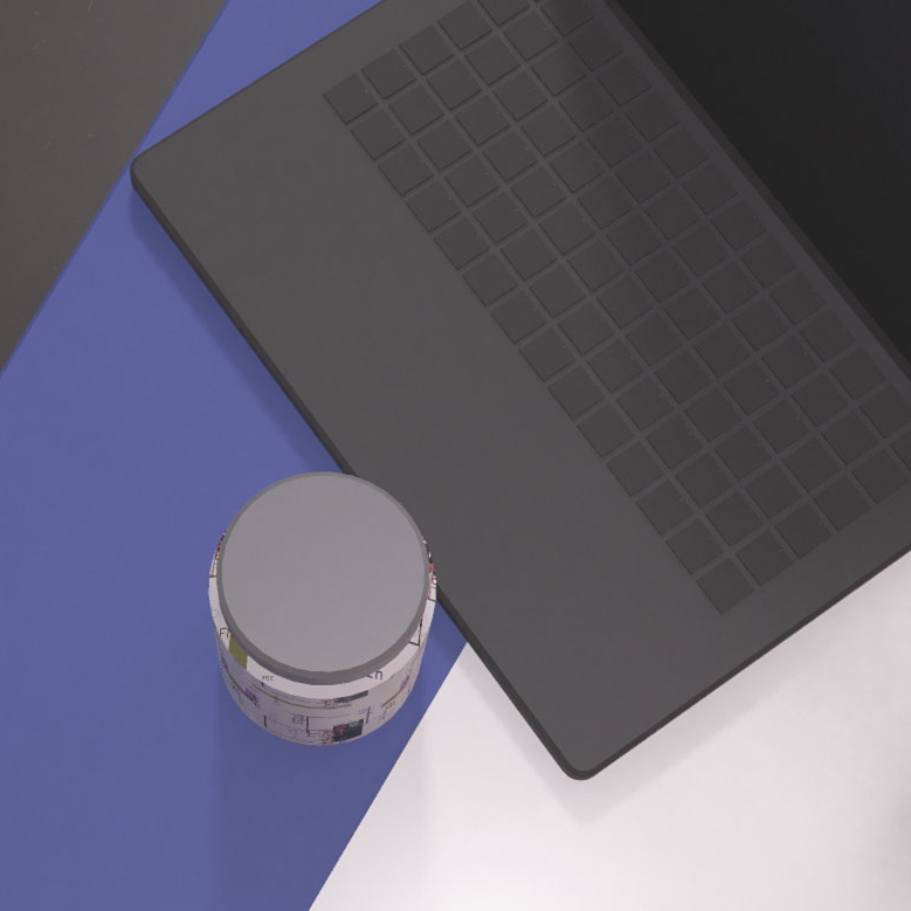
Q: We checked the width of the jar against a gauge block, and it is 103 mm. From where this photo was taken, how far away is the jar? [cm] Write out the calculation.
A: Actual span = 10.3 cm (as stated)
Opposite edges: (214, 625), (435, 591)
Span in the image = √((435 − 214)² + (625 − 591)²) = 224 px
Focal length ≈ 2260 px
Distance = focal length × actual span ÷ span in the image = 2260 × 10.3 ÷ 224 = 103.9 cm
